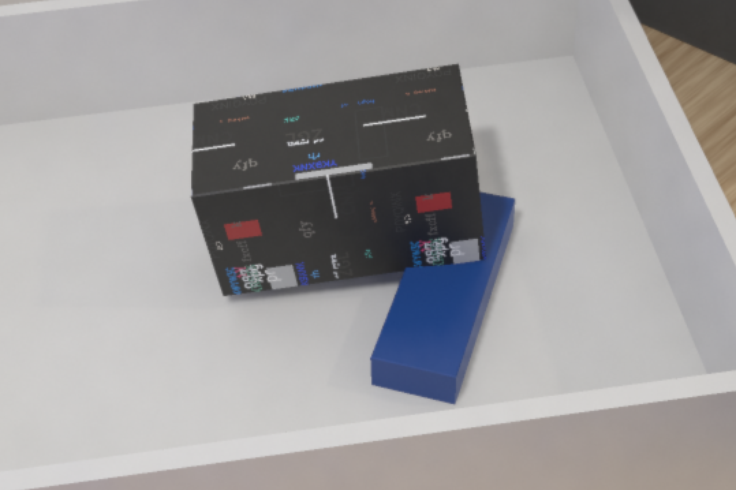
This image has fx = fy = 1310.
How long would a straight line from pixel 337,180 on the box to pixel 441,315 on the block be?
Measured point to point, pixel 337,180 on the box and pixel 441,315 on the block are 0.079 meters apart.
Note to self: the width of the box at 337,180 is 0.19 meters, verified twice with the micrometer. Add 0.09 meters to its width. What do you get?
That would be 0.28 meters.
